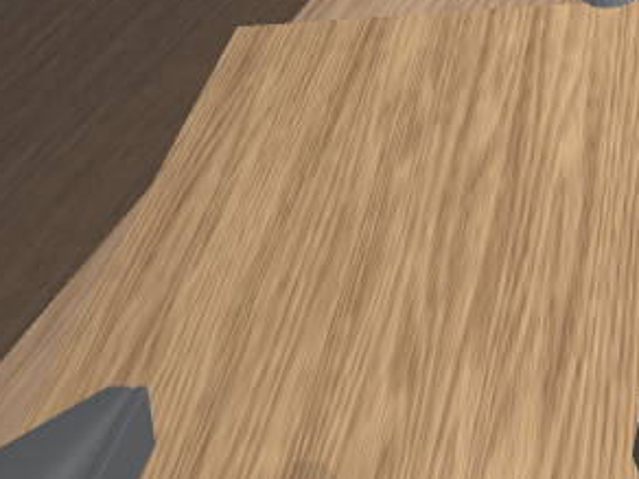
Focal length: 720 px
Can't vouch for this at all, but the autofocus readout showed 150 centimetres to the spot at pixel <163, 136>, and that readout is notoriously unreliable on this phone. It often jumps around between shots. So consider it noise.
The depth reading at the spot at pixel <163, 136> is 193.3 centimetres.
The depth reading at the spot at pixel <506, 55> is 31.1 centimetres.
